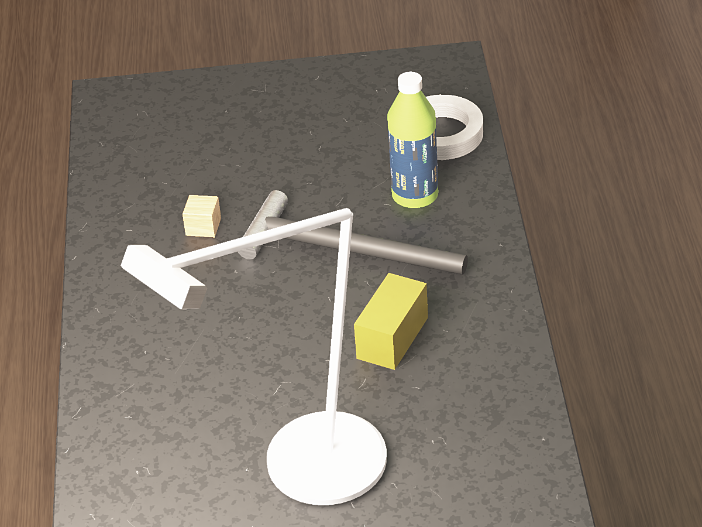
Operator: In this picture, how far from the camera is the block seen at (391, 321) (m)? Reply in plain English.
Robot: It's 2.24 m away.
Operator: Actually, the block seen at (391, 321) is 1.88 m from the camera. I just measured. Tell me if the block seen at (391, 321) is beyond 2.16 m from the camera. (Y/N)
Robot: N
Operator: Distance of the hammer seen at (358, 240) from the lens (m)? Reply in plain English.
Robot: 2.02 m from the camera.
